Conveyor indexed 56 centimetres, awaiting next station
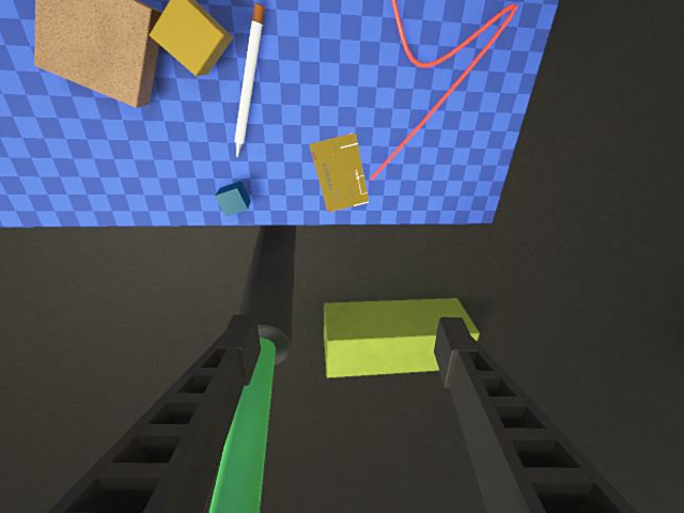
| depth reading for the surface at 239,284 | 146 centimetres |
